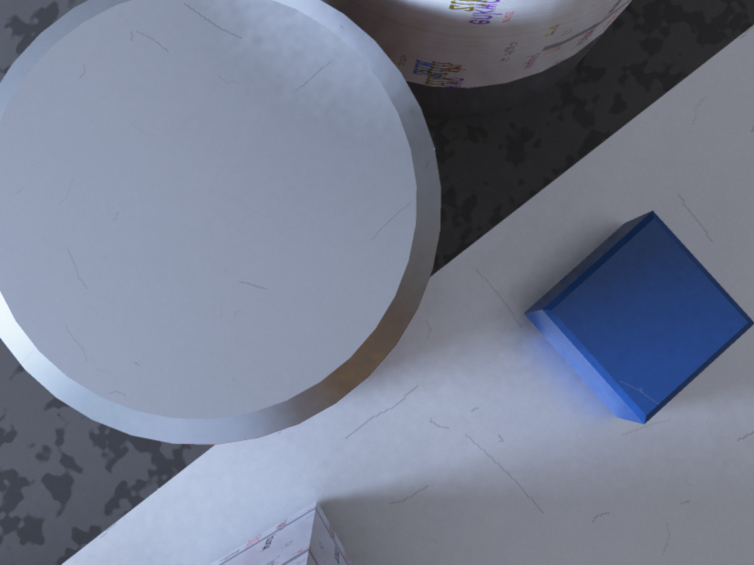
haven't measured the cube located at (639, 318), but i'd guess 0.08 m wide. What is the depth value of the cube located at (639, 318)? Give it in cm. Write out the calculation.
Real size ≈ 3.7 cm
Opposite edges: (578, 374), (700, 263)
Size in the image = √((700 - 578)² + (374 - 263)²) = 165 px
Focal length ≈ 1370 px
Distance from the camera = focal length × real size / size in the image = 1370 × 3.7 / 165 = 30.7 cm
